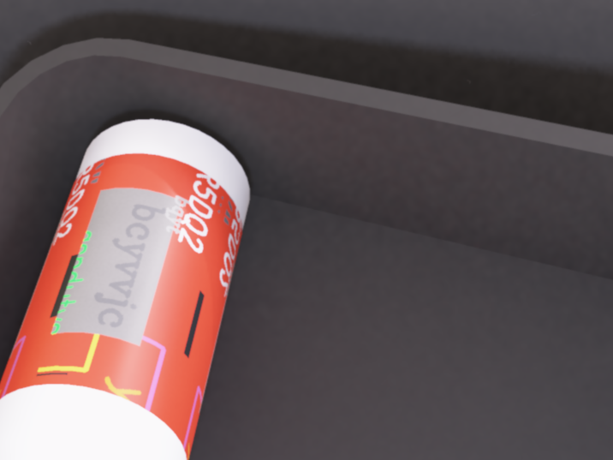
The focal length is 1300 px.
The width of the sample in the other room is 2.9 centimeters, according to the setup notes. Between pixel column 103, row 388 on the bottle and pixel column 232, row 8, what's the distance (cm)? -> 15.2 centimeters
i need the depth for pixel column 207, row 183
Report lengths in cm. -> 38.5 centimeters
